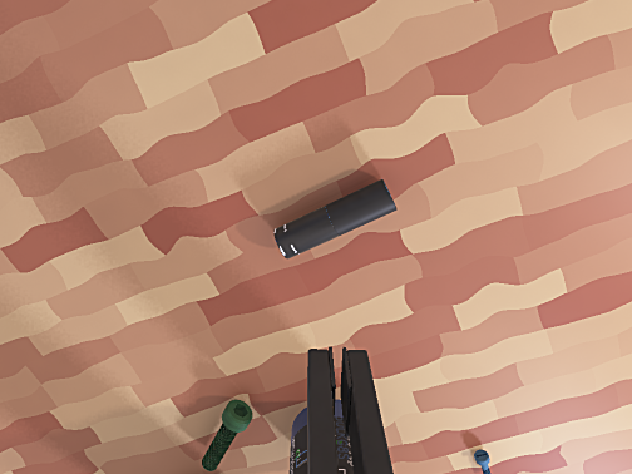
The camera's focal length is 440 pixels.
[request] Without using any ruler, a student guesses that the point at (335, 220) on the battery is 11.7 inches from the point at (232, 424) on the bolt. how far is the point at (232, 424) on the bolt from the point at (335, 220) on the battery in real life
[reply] I'd say 6 inches.
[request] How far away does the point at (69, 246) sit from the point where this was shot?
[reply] Close to 10.1 inches.
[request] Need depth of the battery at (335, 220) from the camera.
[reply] The battery at (335, 220) sits about 9.1 inches away.
